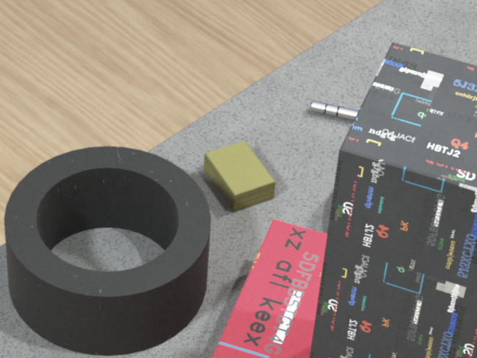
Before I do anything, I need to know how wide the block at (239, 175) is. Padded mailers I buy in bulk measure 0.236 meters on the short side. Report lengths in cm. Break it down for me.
Distance: about 94.2 cm
Edge pixels: (218, 190), (259, 161)
Size in the image = sqrt((259 - 218)^2 + (190 - 161)^2) = 50 px
Focal length: about 1630 px
Physical size = distance * size in the image / focal length = 94.2 * 50 / 1630 = 2.9 cm
